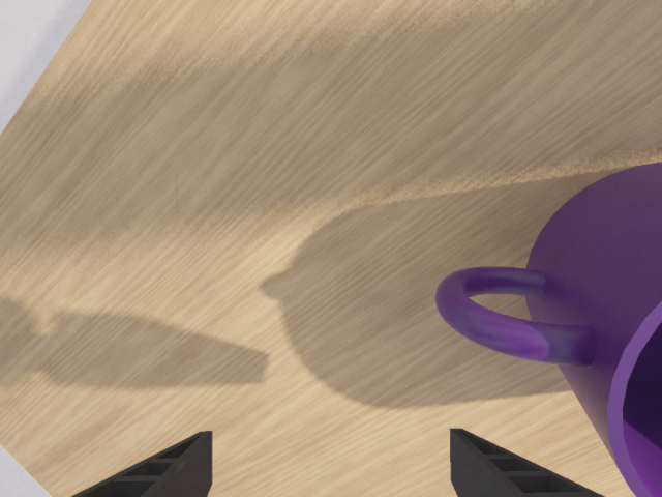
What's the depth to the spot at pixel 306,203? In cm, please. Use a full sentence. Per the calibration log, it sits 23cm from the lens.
Measured from the camera, the spot at pixel 306,203 is 23cm away.
